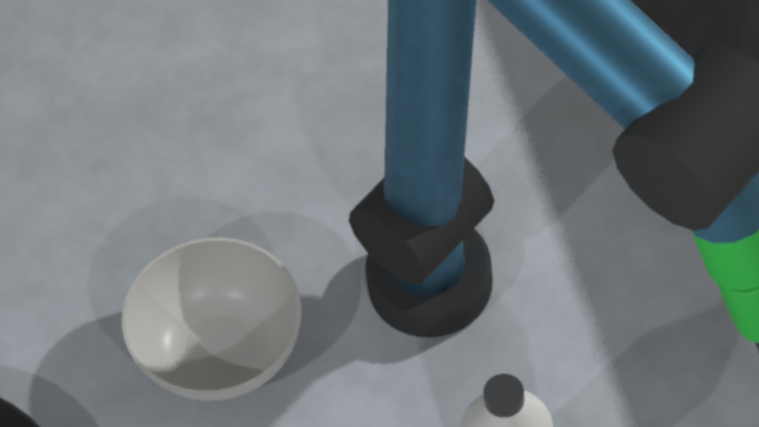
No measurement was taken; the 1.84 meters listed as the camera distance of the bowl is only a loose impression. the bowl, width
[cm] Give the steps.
Distance ≈ 211.0 cm
Edge pixels: (122, 319), (300, 319)
Span in the image = 300 - 122 = 178 px
Focal length ≈ 2590 px
Actual span = distance × span in the image / focal length = 211.0 × 178 / 2590 = 14.5 cm
